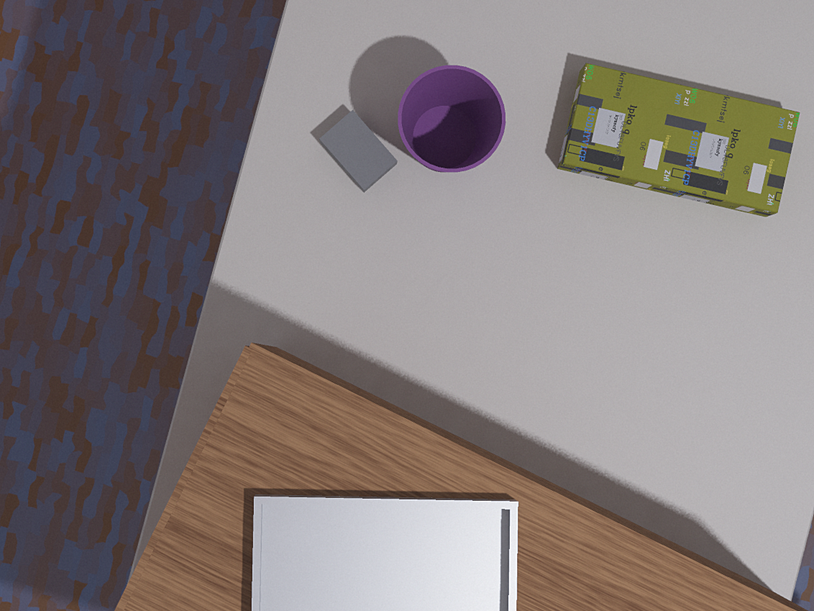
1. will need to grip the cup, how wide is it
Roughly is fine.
9 cm
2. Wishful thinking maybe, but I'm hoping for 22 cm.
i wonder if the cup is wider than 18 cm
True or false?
false
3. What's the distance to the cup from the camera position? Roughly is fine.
129 cm
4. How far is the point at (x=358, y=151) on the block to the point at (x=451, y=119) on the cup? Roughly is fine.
9 cm
